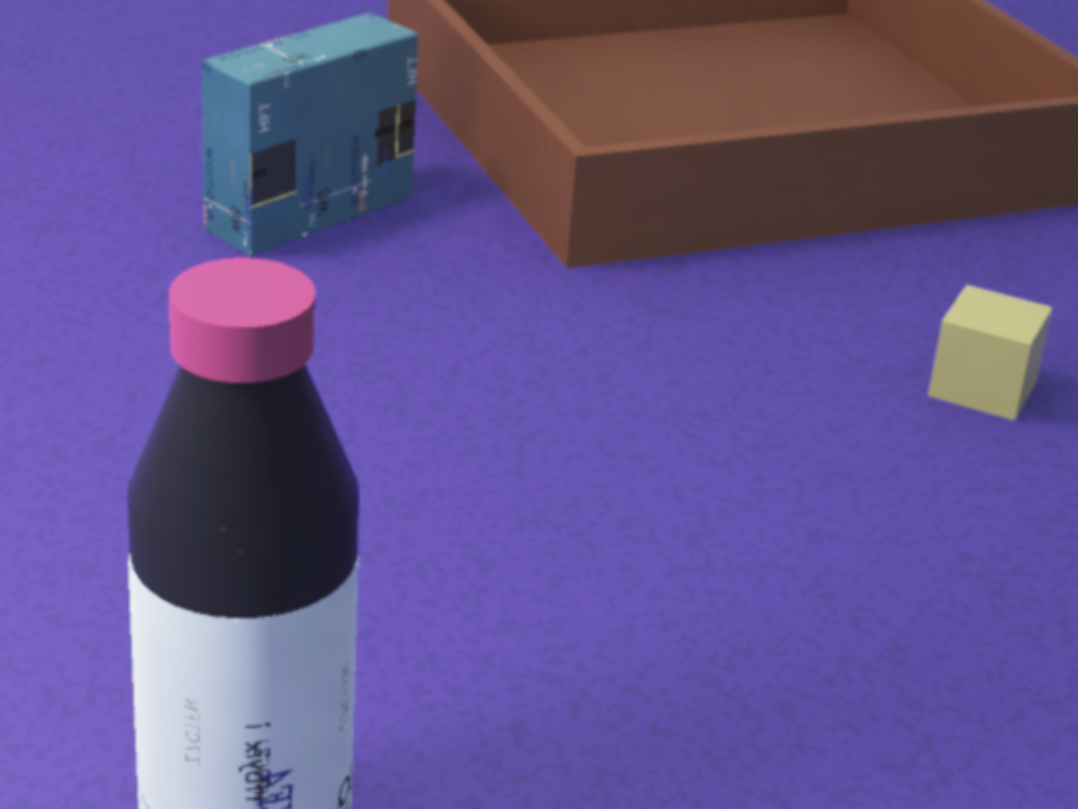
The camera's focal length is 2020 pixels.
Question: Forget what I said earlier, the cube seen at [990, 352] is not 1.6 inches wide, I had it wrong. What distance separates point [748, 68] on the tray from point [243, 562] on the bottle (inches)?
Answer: 24

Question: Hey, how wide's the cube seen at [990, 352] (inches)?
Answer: 1.3

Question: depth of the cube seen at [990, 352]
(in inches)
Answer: 27.4

